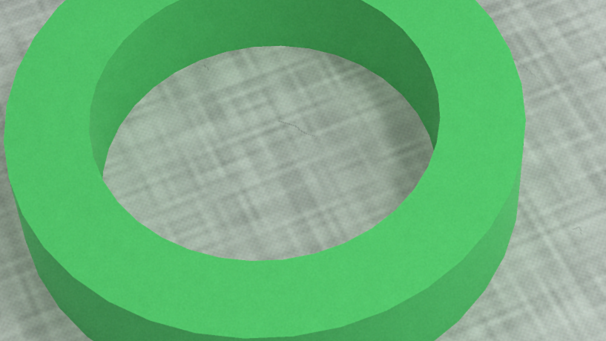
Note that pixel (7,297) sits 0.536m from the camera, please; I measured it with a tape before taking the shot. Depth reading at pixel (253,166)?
It's 0.558m away.
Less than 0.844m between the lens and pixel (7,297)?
Yes.
